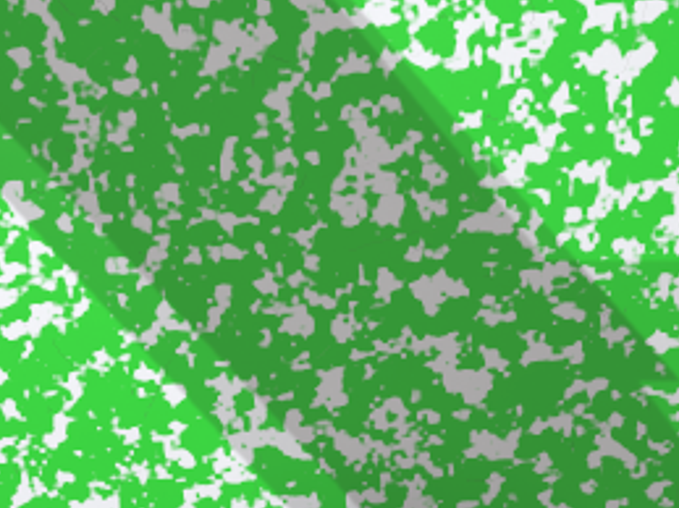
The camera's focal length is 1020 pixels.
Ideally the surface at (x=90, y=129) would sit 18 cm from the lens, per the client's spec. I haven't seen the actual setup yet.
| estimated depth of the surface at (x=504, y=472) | 26 cm |
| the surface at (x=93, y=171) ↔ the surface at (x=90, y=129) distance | 1 cm |
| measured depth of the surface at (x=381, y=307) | 24 cm |
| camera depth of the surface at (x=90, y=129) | 22 cm |
